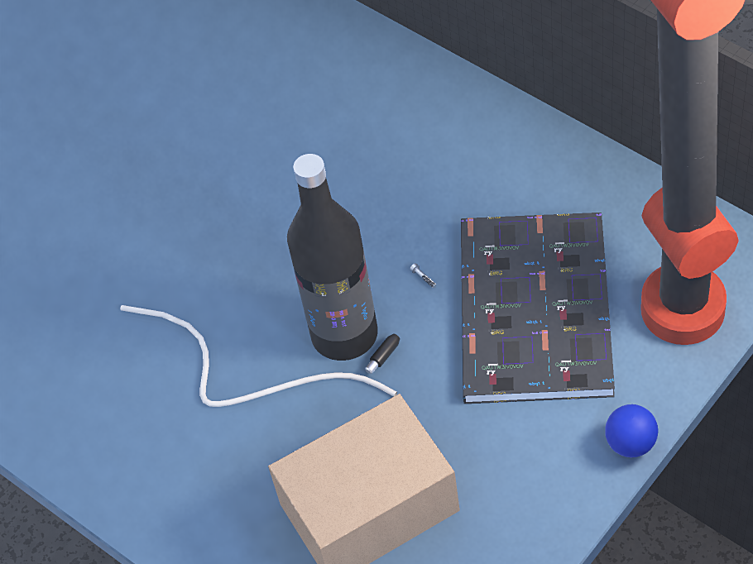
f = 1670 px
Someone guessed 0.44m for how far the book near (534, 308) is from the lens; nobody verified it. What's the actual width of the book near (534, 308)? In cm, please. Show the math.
Depth ≈ 189.0 cm
Edges: (462, 311), (607, 304)
Size in pixels = √((607 - 462)² + (311 - 304)²) = 145 px
True size = depth × size in pixels / focal length = 189.0 × 145 / 1670 = 16.4 cm
